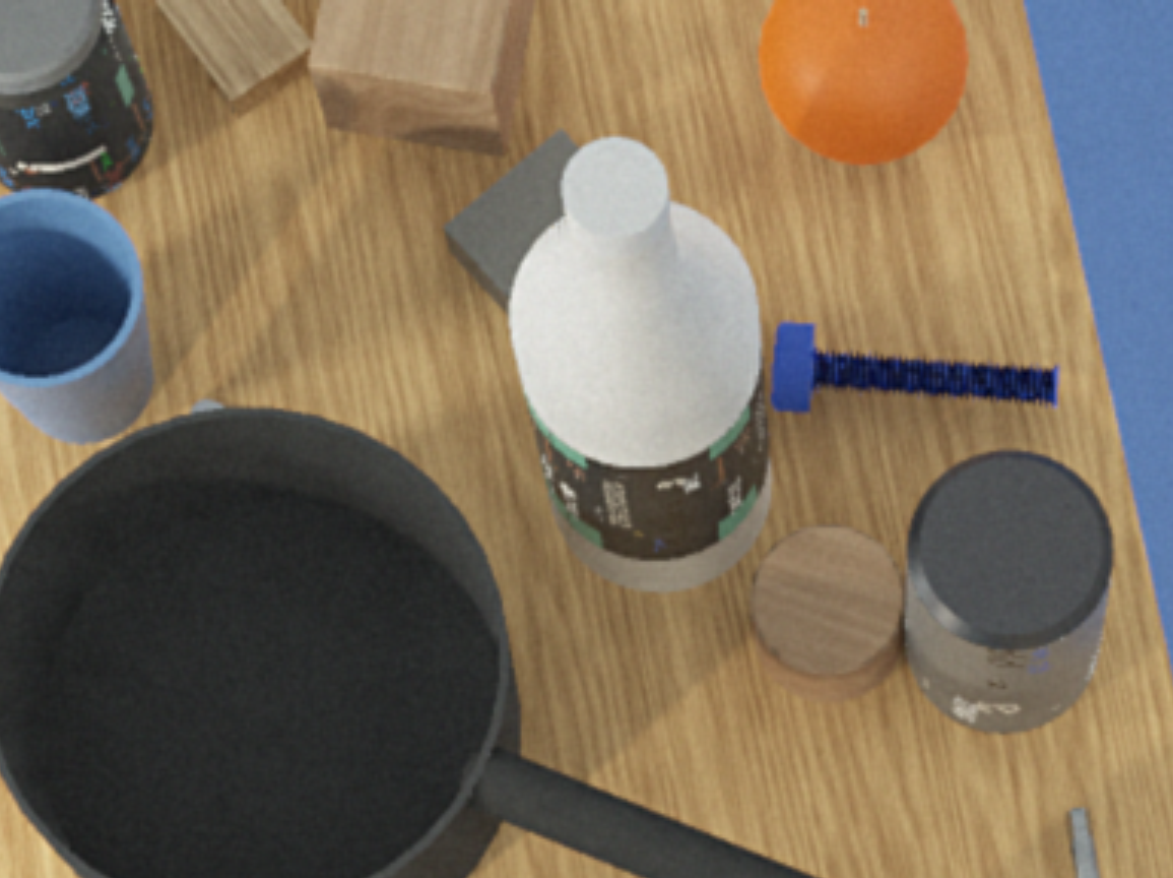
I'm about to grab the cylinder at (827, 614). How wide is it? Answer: 0.05 m.
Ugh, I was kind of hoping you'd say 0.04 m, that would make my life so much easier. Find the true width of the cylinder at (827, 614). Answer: 0.05 m.
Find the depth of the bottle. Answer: 1.55 m.
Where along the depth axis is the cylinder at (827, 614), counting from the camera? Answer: 1.71 m.
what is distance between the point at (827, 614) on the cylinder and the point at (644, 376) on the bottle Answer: 0.18 m.
